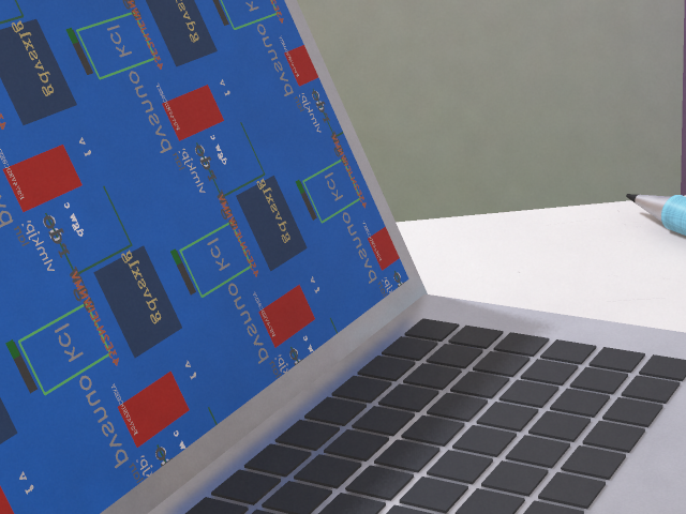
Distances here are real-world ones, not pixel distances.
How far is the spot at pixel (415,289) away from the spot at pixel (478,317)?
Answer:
~3.5 cm
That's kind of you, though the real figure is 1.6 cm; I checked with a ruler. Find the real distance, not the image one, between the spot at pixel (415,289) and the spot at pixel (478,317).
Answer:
1.6 cm
